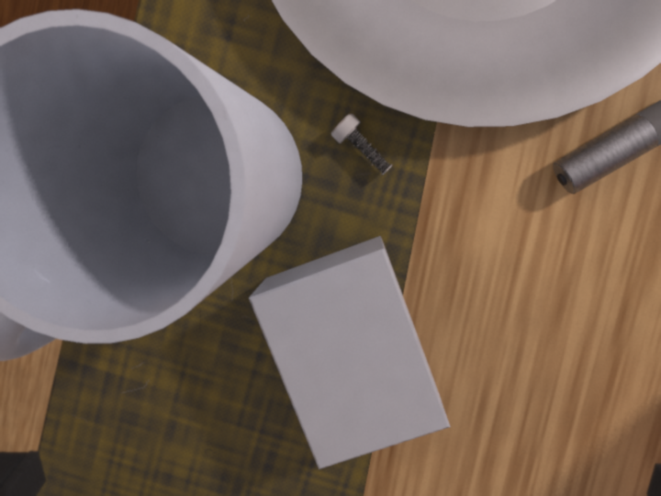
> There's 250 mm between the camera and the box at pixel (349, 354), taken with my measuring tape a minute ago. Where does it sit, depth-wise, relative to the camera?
250 mm
